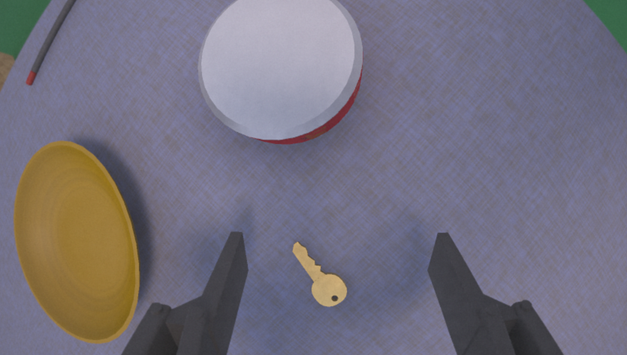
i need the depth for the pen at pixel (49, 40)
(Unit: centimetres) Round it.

20

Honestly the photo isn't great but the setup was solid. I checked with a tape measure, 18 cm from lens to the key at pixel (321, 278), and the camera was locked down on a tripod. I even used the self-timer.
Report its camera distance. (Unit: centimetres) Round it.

18

